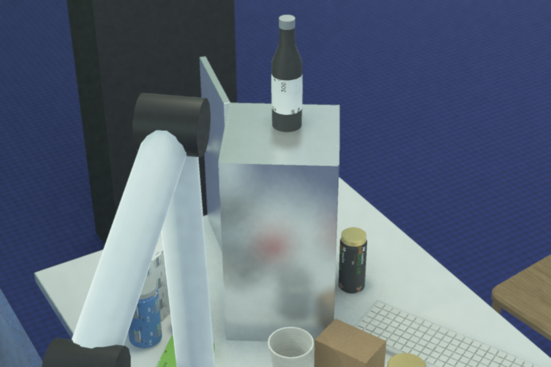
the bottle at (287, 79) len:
0.8 feet
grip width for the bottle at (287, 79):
0.2 feet
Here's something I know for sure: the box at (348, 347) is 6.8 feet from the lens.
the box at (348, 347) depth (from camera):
6.8 feet
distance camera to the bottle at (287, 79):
6.5 feet
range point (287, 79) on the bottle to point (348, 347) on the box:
1.8 feet
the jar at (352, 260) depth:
7.4 feet
